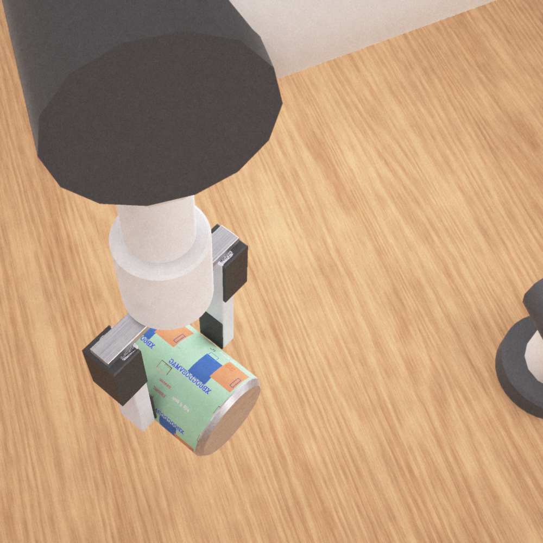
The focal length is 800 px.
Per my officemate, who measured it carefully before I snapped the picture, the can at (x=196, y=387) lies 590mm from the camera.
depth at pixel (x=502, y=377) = 941mm.
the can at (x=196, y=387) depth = 590mm.
